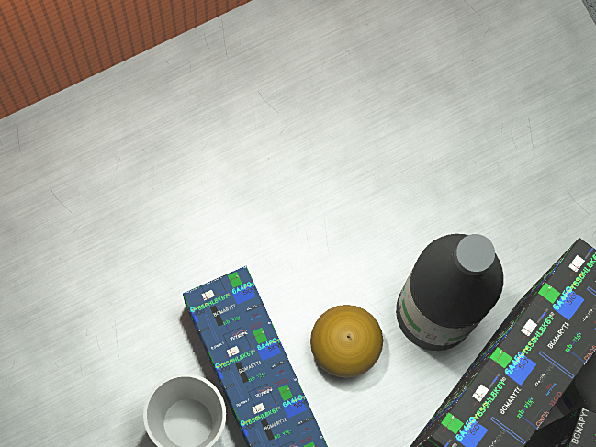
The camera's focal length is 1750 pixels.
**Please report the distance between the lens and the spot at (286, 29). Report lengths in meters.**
1.72

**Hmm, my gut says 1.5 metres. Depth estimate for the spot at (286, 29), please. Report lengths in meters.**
1.72

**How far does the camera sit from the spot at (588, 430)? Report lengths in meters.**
1.37

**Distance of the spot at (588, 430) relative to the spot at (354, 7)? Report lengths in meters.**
0.54

